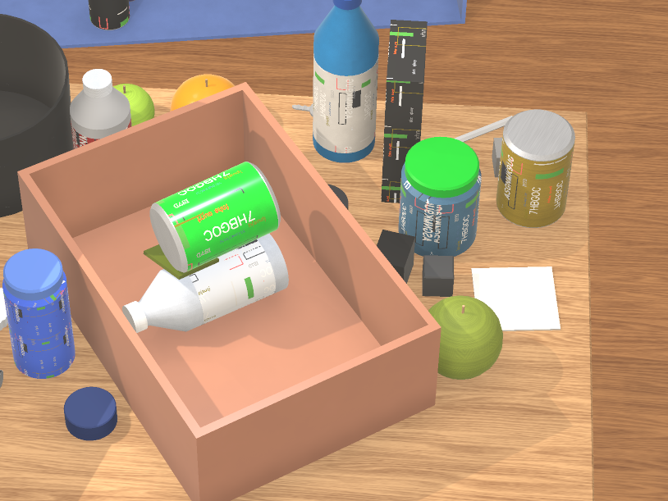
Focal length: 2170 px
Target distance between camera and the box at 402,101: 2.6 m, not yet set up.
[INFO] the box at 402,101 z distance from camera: 2.19 m
